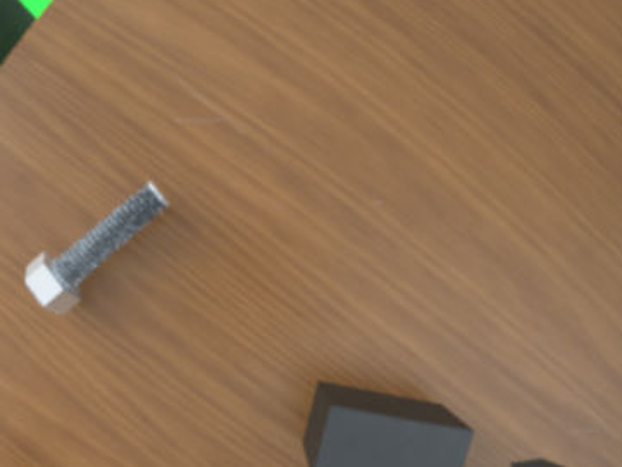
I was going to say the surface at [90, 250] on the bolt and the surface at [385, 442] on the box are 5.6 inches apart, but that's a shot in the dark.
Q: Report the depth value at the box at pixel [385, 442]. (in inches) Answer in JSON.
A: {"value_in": 10.4}
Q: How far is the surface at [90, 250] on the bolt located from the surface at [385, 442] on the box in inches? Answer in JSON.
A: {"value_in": 7.4}
